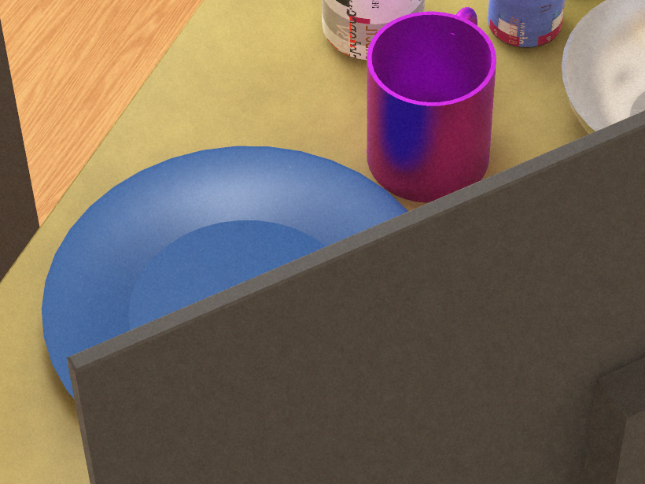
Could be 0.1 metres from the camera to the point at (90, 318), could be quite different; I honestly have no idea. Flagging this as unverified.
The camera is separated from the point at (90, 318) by 1.4 metres.
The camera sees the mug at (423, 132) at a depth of 1.4 metres.
